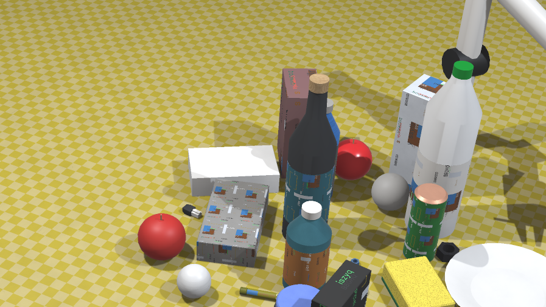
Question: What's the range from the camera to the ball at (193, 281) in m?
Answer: 1.38 m

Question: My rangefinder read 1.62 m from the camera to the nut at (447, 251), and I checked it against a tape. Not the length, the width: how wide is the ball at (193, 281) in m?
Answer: 0.05 m

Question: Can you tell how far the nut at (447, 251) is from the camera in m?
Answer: 1.62 m

